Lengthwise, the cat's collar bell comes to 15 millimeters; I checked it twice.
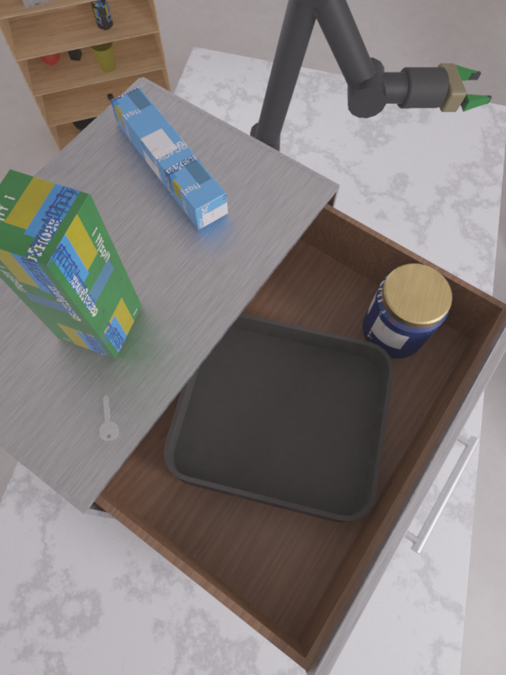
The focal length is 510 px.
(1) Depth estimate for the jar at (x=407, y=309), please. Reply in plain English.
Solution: The camera is separated from the jar at (x=407, y=309) by 587 millimeters.
